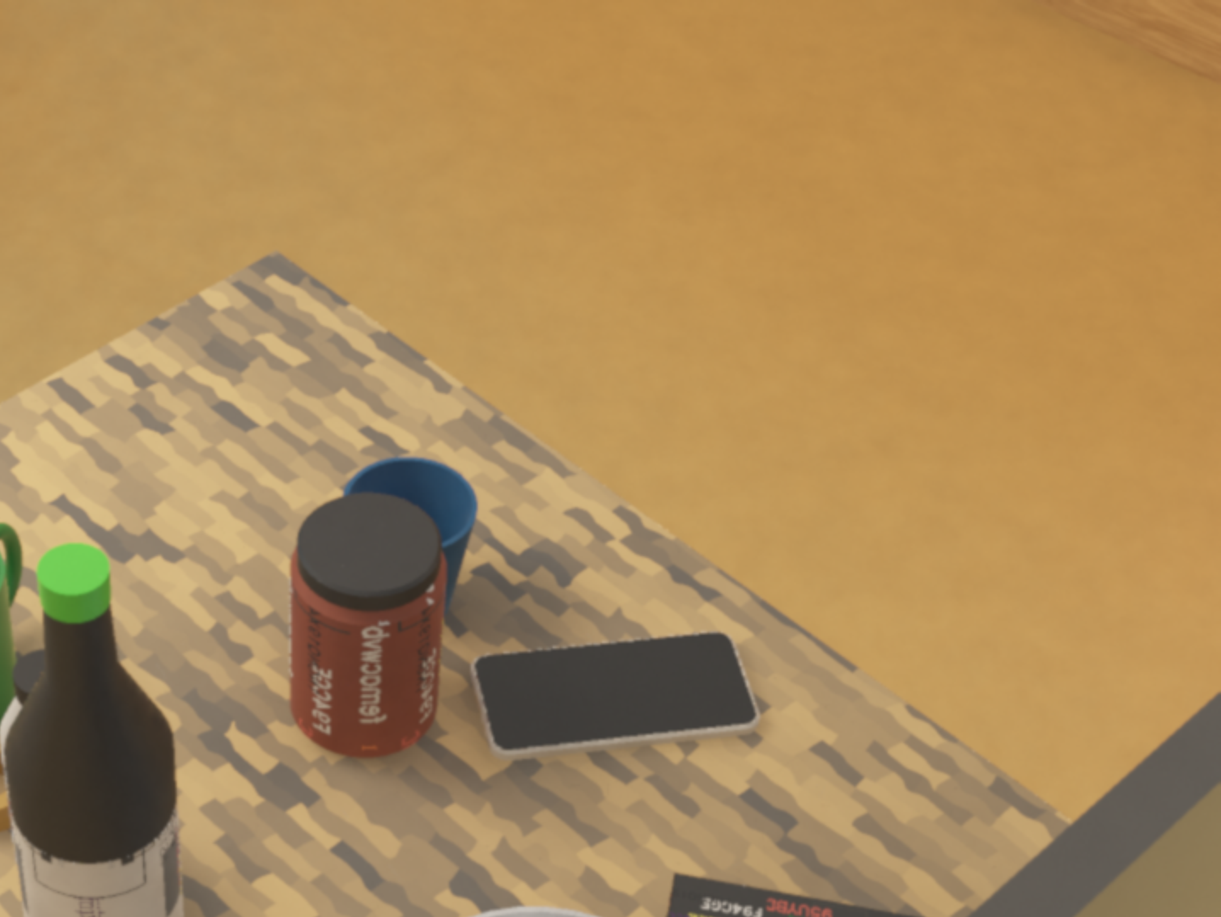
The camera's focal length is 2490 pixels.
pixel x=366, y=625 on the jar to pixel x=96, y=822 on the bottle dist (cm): 22.9
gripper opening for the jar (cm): 8
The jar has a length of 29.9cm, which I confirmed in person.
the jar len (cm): 29.9
